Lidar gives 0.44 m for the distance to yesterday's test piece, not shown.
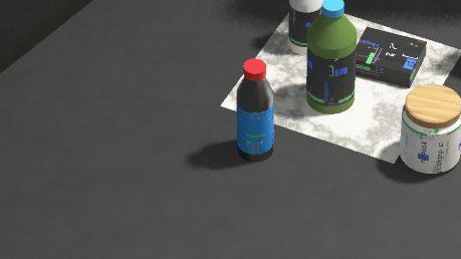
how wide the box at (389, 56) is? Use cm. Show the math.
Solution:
Distance from the camera: about 292.1 cm
Edges: (356, 49), (420, 65)
Apparent size = sqrt((420 - 356)^2 + (65 - 49)^2) = 66 px
Focal length: about 2040 px
True size = distance from the camera * apparent size / focal length = 292.1 * 66 / 2040 = 9.5 cm
